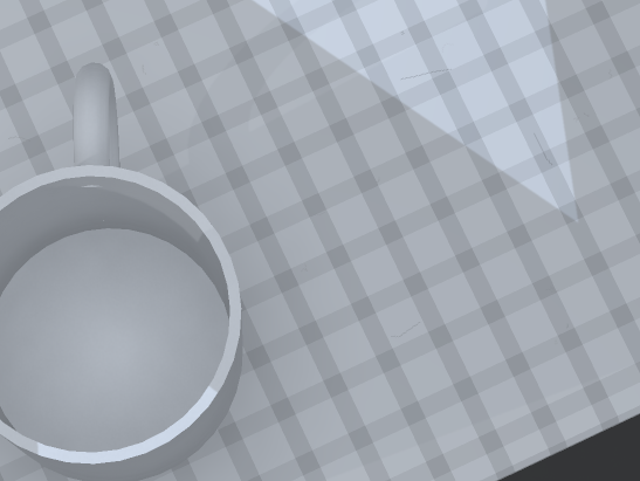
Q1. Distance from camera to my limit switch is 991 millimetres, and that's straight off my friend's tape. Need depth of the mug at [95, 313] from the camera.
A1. 767 millimetres

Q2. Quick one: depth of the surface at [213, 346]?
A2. 767 millimetres

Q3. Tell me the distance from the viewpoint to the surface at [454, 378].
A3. 771 millimetres

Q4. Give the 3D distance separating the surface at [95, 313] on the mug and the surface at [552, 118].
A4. 152 millimetres

